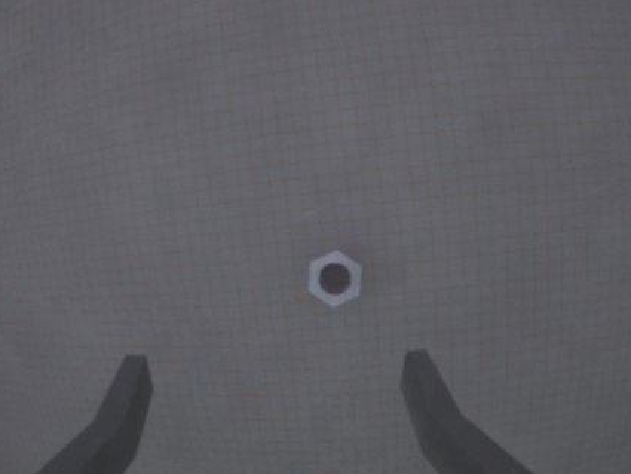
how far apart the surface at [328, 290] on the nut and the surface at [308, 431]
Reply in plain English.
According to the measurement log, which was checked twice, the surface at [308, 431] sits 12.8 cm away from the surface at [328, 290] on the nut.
12.8 cm
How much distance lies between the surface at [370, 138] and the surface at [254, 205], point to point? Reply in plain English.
9.7 cm
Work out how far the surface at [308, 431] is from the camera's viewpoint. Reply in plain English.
The camera is 36.2 cm from the surface at [308, 431].
